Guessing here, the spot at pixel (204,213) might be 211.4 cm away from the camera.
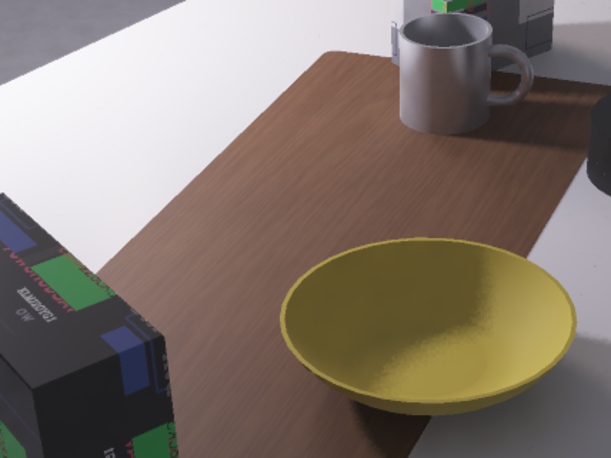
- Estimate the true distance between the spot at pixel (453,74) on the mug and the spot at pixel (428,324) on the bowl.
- Going straight from the spot at pixel (453,74) on the mug to the spot at pixel (428,324) on the bowl covers 29.1 cm.
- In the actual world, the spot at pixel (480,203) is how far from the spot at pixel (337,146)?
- A straight line from the spot at pixel (480,203) to the spot at pixel (337,146) would be 15 cm long.
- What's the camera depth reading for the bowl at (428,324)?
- The range from the camera to the bowl at (428,324) is 93 cm.
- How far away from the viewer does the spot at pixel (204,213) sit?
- The spot at pixel (204,213) sits 108 cm from the camera.
